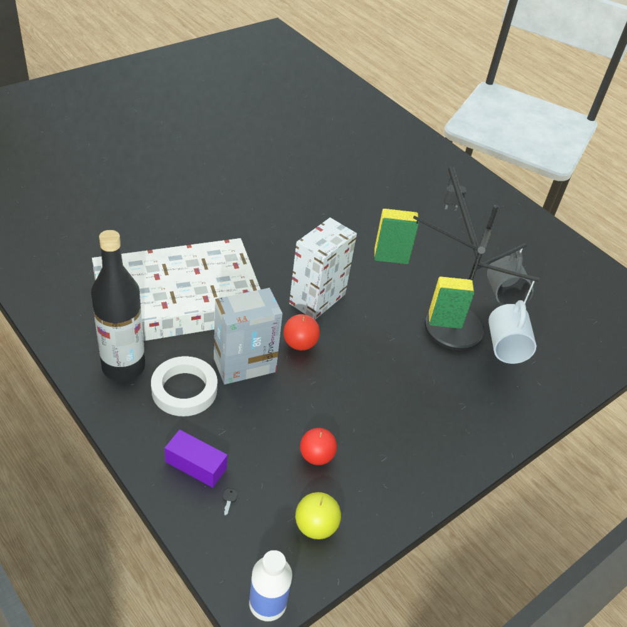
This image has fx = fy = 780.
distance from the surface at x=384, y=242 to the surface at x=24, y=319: 0.67 metres
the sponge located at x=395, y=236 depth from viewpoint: 1.37 metres
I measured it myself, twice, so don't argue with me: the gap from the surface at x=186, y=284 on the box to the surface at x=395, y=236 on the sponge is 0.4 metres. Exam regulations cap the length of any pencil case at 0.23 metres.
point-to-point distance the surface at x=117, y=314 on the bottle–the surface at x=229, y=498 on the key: 0.34 metres
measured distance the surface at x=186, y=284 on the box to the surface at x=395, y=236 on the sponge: 0.4 metres
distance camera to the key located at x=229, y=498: 1.21 metres
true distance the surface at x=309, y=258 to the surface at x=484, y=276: 0.43 metres
